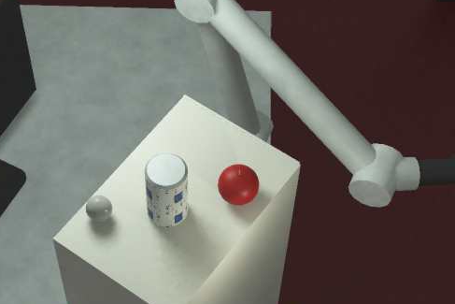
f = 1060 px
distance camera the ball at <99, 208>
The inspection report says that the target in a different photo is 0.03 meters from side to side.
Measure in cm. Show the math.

Physical span ≈ 4.0 cm
Edges: (86, 208), (111, 208)
Span in the image = 111 - 86 = 25 px
Depth = focal length * physical span / span in the image = 1060 * 4.0 / 25 = 169.6 cm
